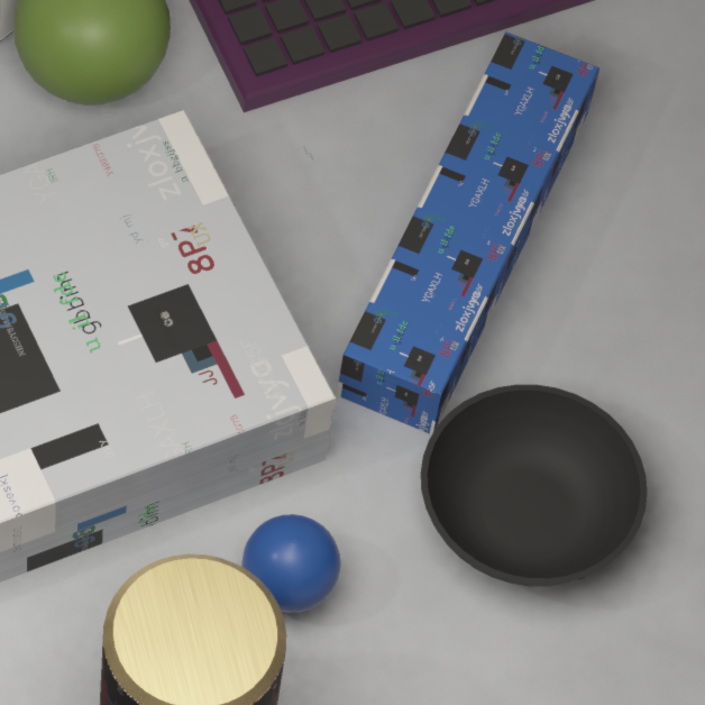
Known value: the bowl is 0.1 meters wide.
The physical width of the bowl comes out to 0.1 meters.
